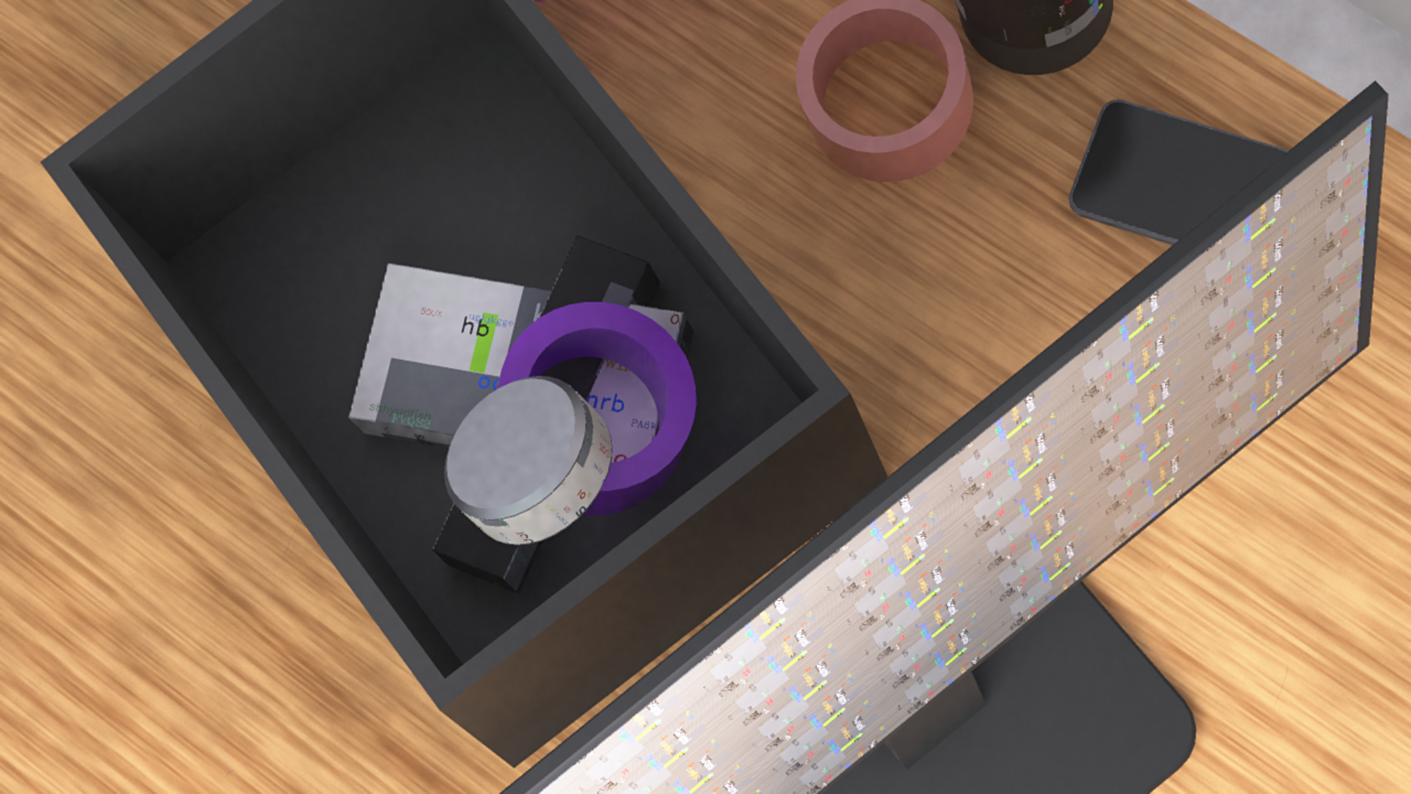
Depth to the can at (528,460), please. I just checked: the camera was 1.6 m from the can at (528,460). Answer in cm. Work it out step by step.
Distance ~ 160.0 cm (as stated)
Answer: 160.0 cm
